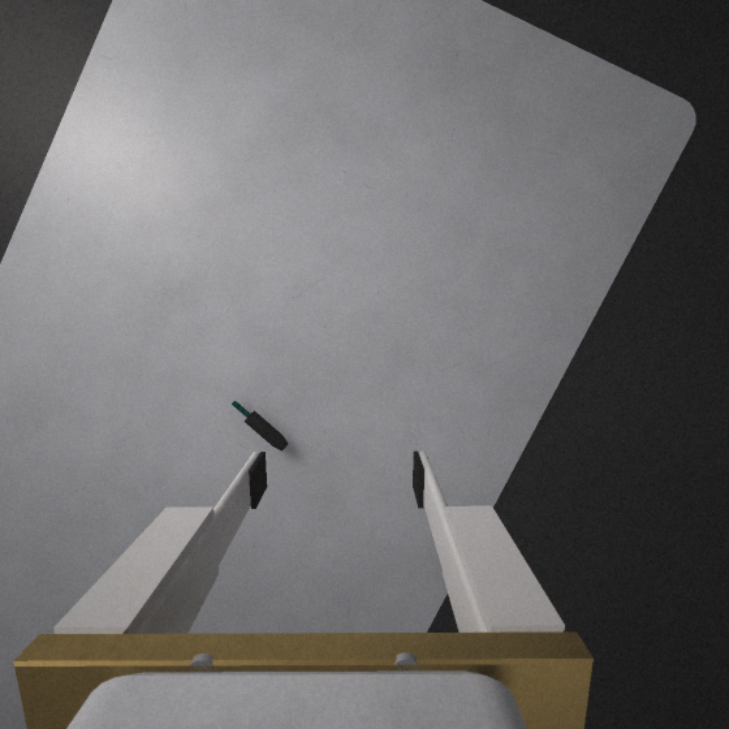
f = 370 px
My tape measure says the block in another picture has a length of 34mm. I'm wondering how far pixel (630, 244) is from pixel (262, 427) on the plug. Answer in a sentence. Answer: The vector from pixel (262, 427) on the plug to pixel (630, 244) has a length of 259mm.
